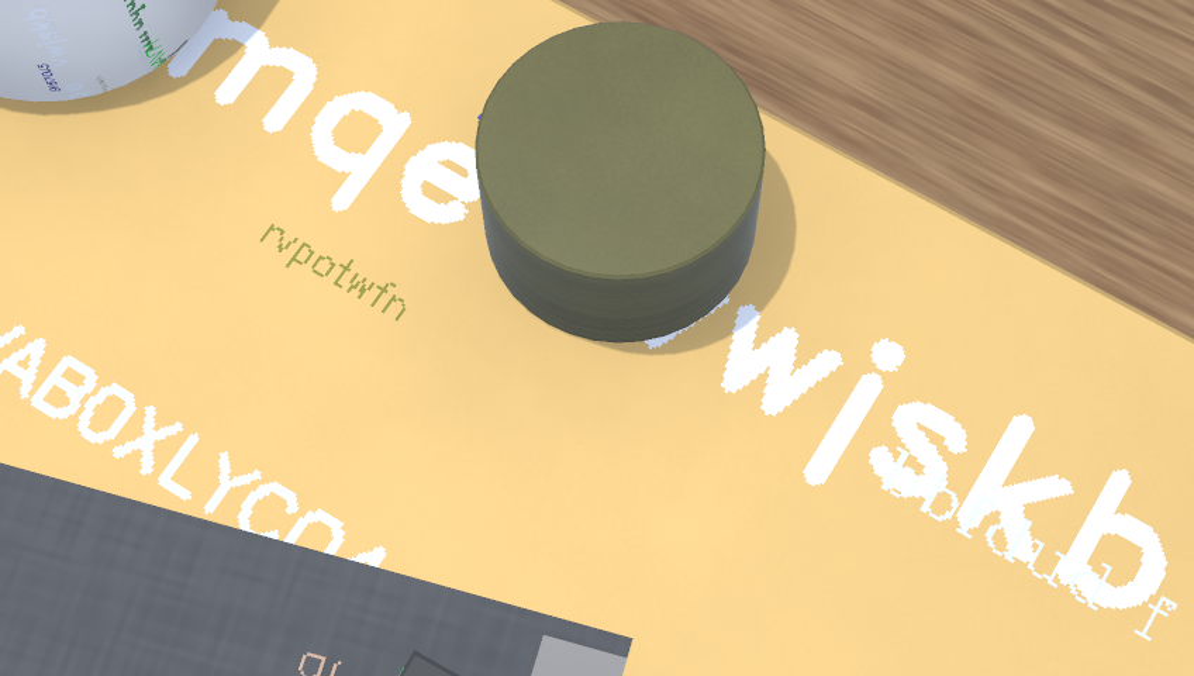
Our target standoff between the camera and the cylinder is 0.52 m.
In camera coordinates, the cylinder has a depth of 0.409 m.
